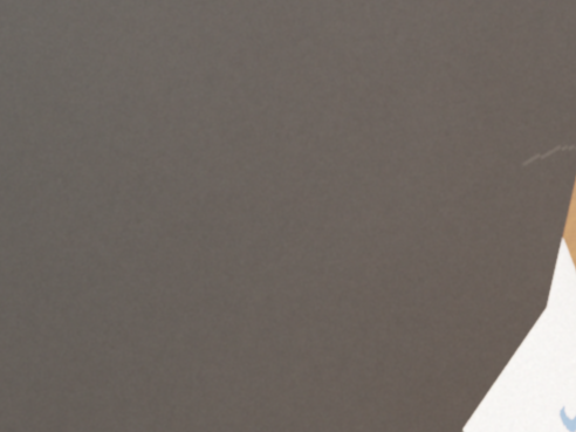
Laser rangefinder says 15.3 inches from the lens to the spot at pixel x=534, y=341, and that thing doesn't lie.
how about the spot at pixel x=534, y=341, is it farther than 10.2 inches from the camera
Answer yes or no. yes
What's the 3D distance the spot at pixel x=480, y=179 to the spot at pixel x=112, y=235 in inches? I get 1.2 inches.
